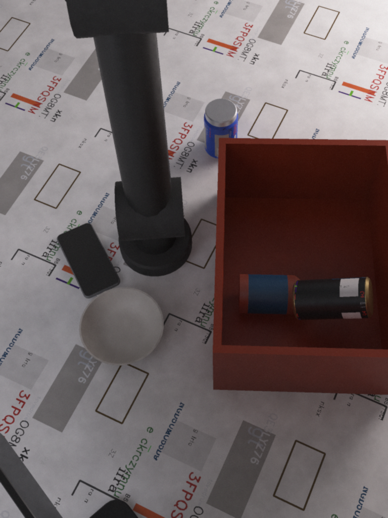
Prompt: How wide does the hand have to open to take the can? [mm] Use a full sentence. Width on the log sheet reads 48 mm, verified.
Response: The can has a width of 48 mm.

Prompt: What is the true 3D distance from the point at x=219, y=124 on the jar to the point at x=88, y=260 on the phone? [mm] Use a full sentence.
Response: The segment joining the point at x=219, y=124 on the jar and the point at x=88, y=260 on the phone has a length of 266 mm.

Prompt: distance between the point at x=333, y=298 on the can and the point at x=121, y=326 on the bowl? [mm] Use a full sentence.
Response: Taking depth into account, the point at x=333, y=298 on the can and the point at x=121, y=326 on the bowl are 282 mm apart.

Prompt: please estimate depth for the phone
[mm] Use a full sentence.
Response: The camera depth at the phone is 966 mm.

